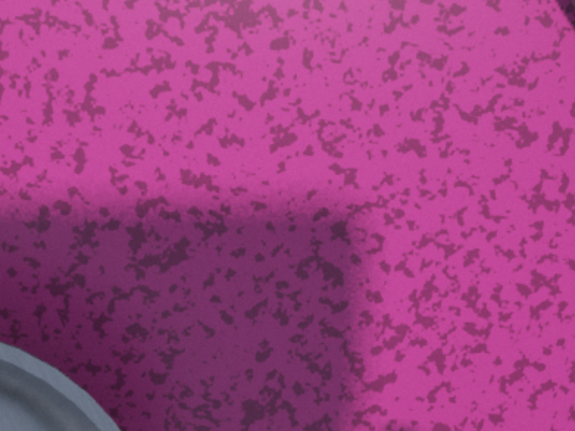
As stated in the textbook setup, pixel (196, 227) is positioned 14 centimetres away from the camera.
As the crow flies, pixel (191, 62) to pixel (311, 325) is 4.6 centimetres.
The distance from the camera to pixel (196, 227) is 14 centimetres.
